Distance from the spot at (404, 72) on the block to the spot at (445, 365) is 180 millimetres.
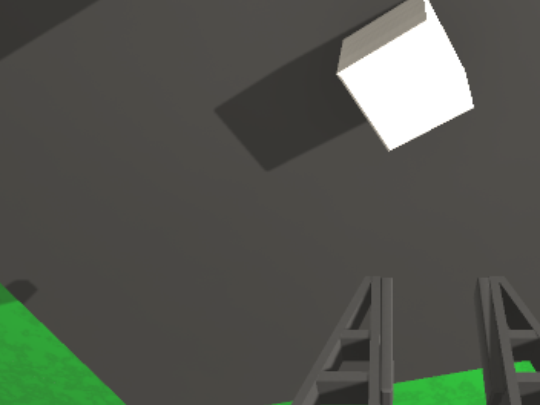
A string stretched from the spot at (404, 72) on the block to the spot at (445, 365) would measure 180 millimetres.
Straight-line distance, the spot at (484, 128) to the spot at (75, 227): 179 millimetres.
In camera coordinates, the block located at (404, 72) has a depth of 161 millimetres.
